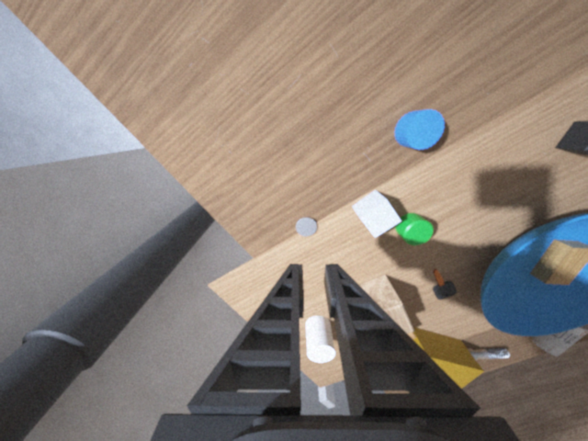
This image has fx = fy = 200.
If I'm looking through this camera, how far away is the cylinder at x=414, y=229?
18.7 cm
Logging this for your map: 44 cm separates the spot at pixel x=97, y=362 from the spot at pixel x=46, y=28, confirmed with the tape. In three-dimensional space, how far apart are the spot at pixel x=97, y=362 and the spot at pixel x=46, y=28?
44 cm
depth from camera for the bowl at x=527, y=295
24 cm
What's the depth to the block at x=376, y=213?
17.4 cm
